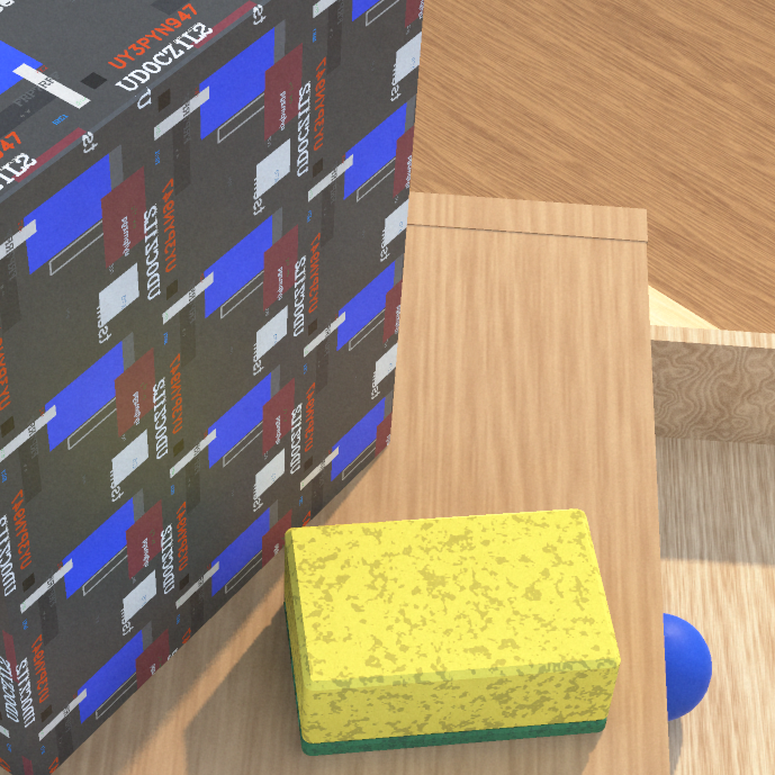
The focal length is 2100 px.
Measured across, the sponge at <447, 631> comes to 3 inches.
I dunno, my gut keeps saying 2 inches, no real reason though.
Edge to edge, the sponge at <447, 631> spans 3 inches.
